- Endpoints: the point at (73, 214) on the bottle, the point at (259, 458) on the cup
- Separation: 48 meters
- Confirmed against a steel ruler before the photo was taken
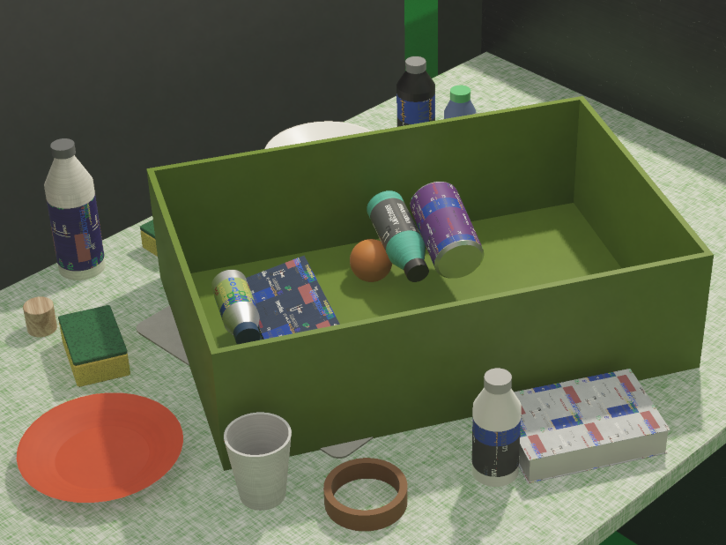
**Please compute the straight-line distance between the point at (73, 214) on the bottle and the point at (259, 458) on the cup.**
About 0.53 meters, going by the photo. Is 48 meters a typo?

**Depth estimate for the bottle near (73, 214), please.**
2.08 meters

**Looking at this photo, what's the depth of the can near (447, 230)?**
2.01 meters

